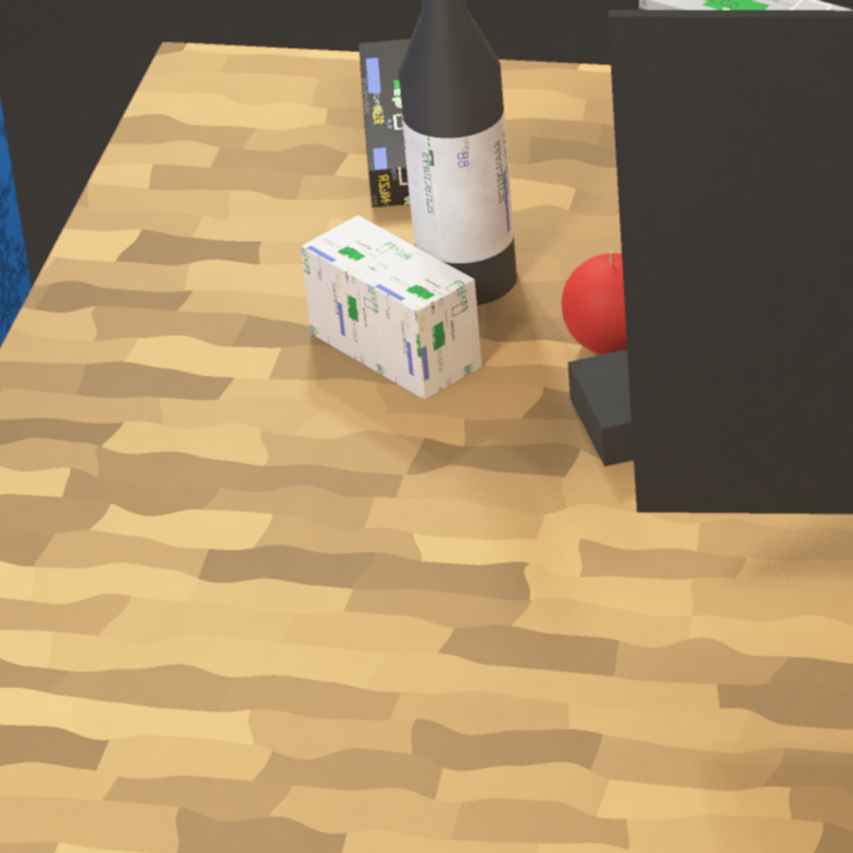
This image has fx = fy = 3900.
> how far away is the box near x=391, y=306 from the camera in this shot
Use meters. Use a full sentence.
The z-distance from the camera to the box near x=391, y=306 is 2.84 meters.
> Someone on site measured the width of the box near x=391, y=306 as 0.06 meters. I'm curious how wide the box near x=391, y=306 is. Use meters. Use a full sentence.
Width-wise, the box near x=391, y=306 comes in at 0.06 meters.
